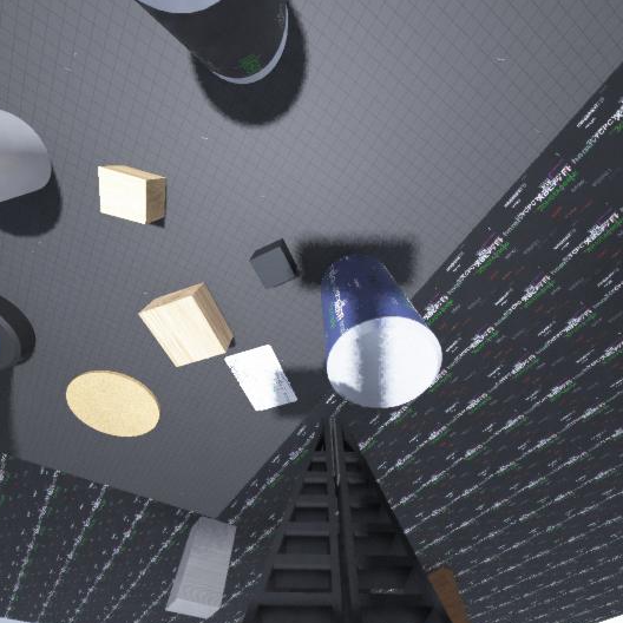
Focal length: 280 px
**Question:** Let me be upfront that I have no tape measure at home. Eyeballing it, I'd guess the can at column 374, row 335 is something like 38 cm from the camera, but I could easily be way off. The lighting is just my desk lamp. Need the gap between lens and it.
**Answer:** 14.8 cm from the camera.

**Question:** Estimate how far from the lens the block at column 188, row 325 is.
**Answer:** Its depth is about 24.8 cm.

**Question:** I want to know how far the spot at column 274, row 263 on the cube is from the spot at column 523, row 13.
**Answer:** 23 cm

